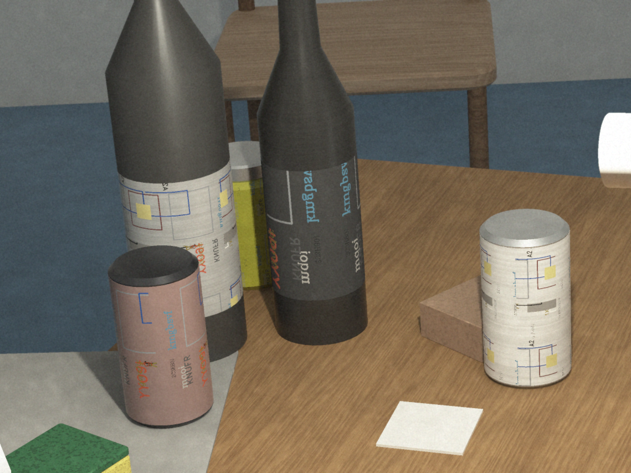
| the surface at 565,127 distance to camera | 352 centimetres |
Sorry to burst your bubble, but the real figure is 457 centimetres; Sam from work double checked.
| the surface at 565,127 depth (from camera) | 457 centimetres |
